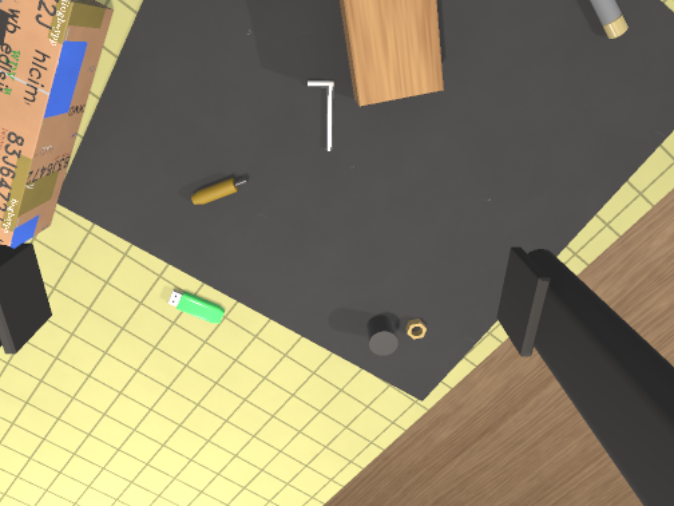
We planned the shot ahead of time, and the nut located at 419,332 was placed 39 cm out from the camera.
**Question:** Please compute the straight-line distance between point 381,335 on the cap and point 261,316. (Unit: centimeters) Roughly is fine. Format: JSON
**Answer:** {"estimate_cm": 10}

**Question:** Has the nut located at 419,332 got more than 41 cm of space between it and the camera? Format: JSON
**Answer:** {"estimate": false}

